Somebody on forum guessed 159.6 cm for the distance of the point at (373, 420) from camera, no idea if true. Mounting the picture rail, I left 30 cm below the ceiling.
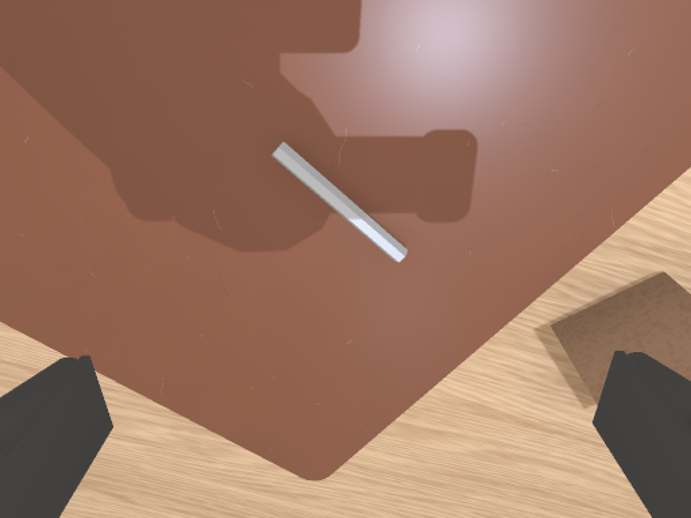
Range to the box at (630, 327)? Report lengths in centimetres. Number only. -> 20
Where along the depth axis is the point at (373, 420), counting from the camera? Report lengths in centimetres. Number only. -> 26.7
